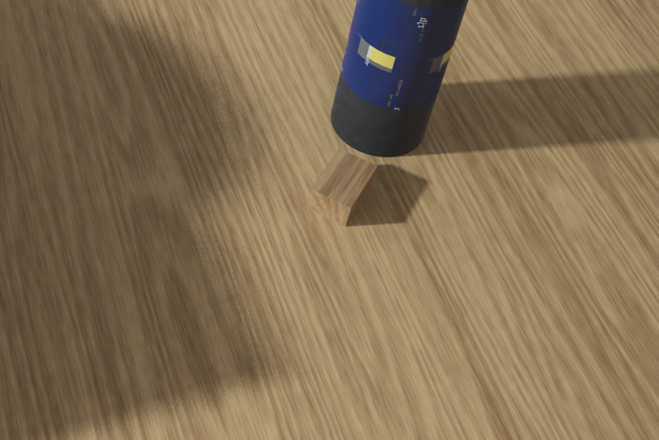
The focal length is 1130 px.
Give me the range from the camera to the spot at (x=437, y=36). 0.62m.
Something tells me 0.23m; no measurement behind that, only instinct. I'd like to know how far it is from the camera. 0.62m.
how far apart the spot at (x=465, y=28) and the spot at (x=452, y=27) 0.16m.
